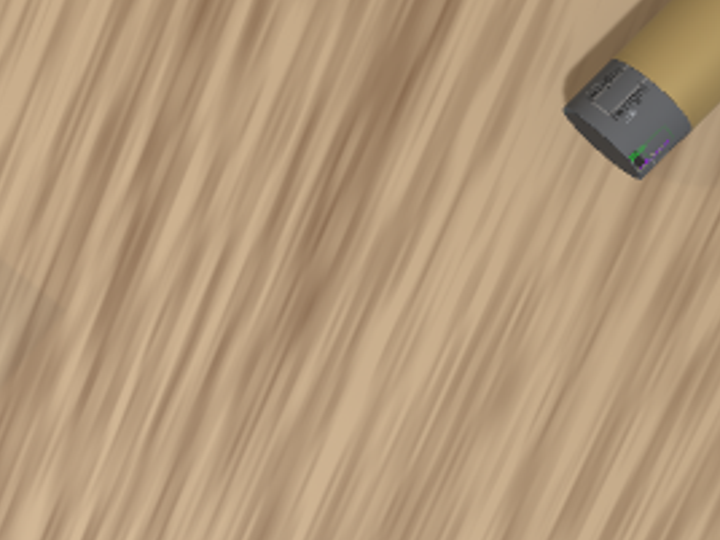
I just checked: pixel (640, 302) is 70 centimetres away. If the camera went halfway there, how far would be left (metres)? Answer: 0.35 metres
